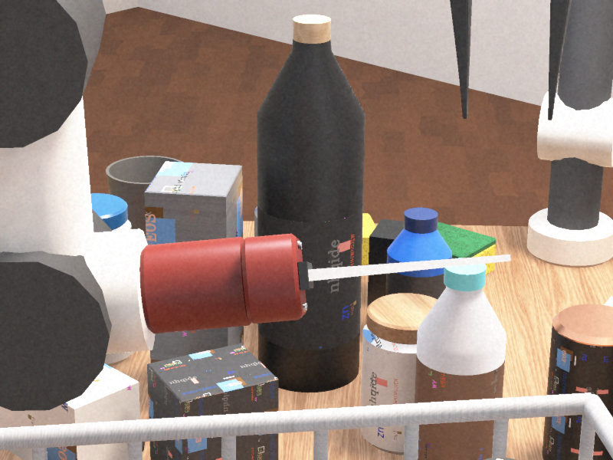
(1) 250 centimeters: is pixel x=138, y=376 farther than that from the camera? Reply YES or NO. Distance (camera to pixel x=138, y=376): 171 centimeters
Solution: NO.
